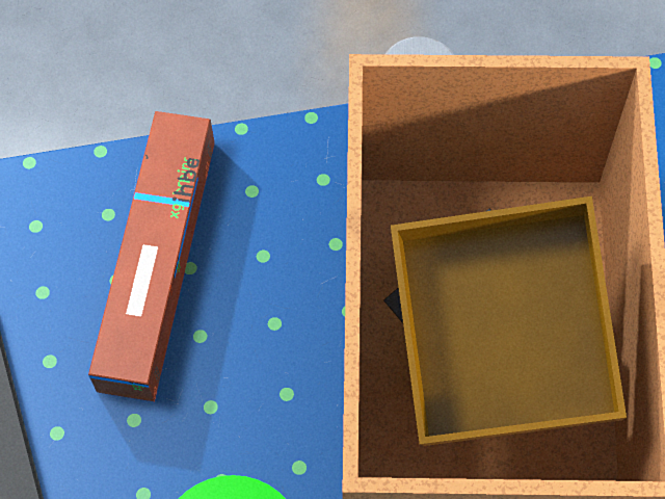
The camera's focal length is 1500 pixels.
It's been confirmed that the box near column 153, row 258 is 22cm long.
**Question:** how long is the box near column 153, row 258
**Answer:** 22cm

